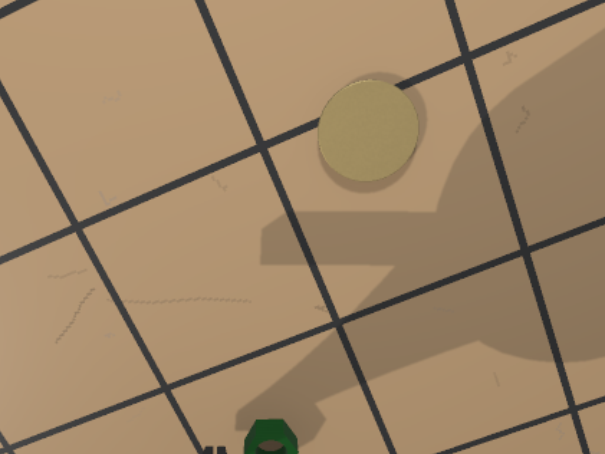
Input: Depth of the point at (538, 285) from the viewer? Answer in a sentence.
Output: I'd say 14.6 cm.
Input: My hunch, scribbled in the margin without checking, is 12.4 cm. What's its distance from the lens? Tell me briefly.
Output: Looks like 14.6 cm.
